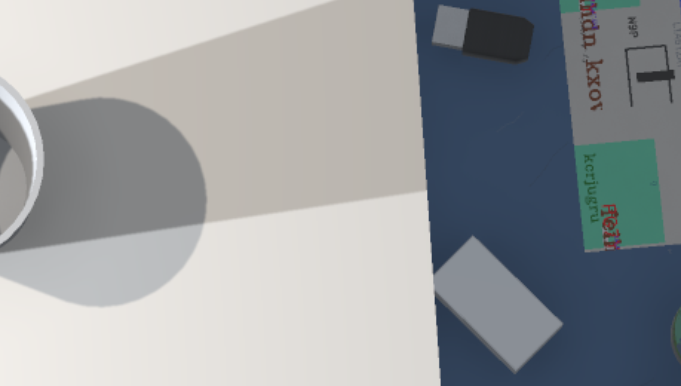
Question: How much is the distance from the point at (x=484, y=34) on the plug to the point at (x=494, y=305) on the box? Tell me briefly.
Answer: About 0.15 m apart.

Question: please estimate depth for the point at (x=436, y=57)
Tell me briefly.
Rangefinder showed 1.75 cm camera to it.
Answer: About 1.75 m, going by the photo. Is 1.75 cm a typo?

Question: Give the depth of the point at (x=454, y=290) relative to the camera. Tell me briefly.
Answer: About 1.71 m.

